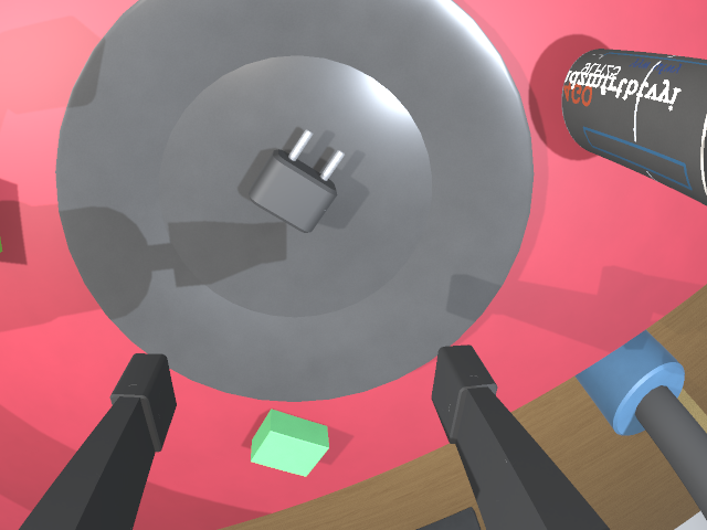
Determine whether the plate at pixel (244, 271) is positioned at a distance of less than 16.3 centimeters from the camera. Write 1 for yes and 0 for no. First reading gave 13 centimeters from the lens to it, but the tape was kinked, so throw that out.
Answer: 0
